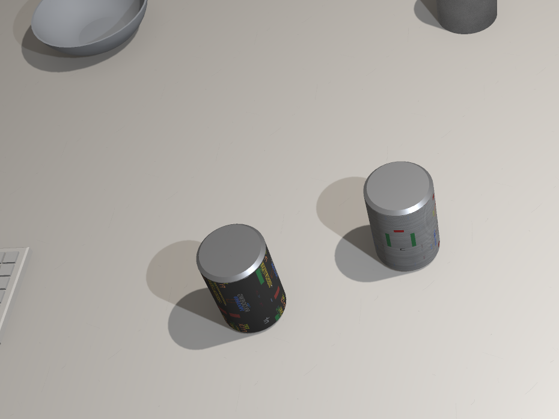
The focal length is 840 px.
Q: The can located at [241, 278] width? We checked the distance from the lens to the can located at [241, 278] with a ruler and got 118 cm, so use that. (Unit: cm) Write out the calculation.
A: Distance from the camera = 118.0 cm (from the question)
Edge pixels: (210, 291), (274, 265)
Span in the image = √((274 - 210)² + (291 - 265)²) = 69 px
Physical span = distance from the camera · span in the image / focal length = 118.0 · 69 / 840 = 9.7 cm
